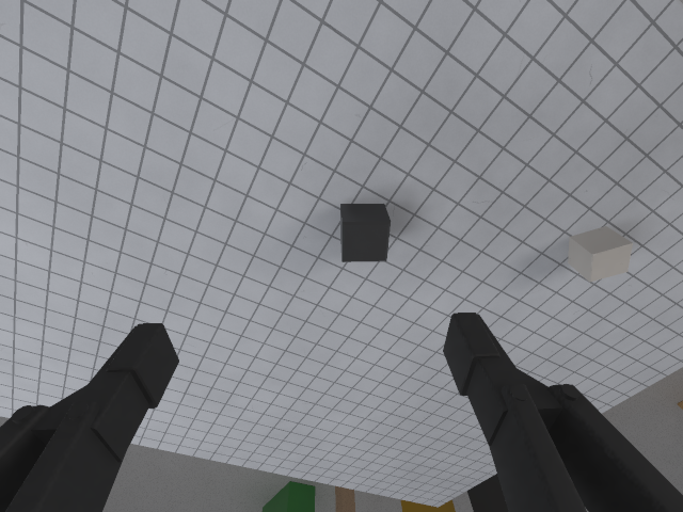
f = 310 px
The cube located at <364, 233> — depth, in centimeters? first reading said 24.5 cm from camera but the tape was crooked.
17.5 centimeters.

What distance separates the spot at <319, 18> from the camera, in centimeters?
14.3 centimeters.

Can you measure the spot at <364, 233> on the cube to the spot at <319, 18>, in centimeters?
10.3 centimeters.

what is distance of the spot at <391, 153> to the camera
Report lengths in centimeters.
17.8 centimeters.

